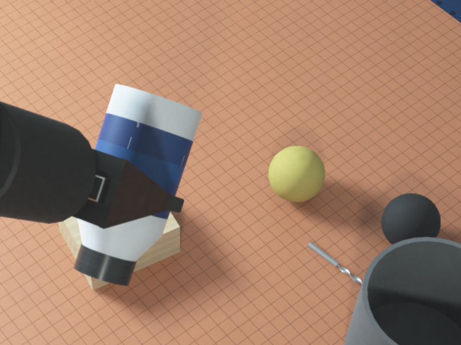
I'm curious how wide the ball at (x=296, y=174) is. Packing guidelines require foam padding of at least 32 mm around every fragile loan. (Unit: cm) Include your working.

Distance from the camera ≈ 67.1 cm
Edge pixels: (269, 174), (325, 174)
Span in pixels = 325 − 269 = 56 px
Focal length ≈ 960 px
True span = distance from the camera × span in pixels / focal length = 67.1 × 56 / 960 = 3.9 cm
